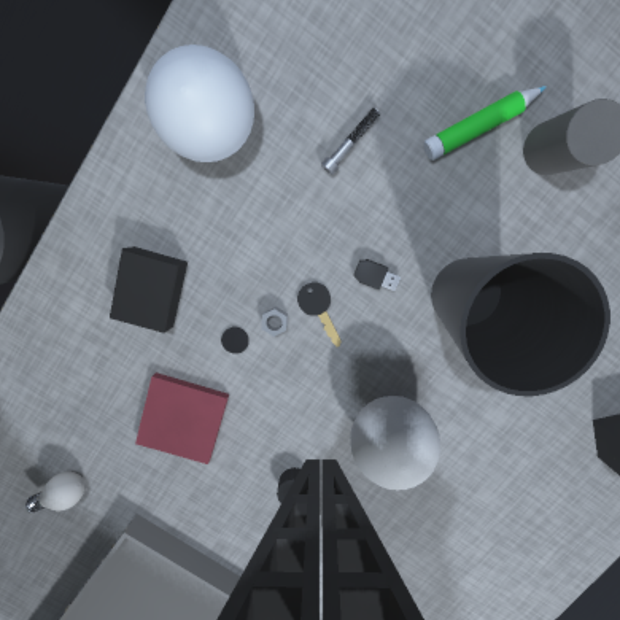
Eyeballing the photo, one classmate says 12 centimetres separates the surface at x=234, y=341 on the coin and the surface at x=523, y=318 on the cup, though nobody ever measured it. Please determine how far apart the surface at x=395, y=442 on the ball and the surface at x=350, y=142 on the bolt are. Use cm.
roughly 21 centimetres
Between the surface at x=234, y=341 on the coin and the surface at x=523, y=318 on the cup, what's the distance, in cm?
roughly 21.5 centimetres
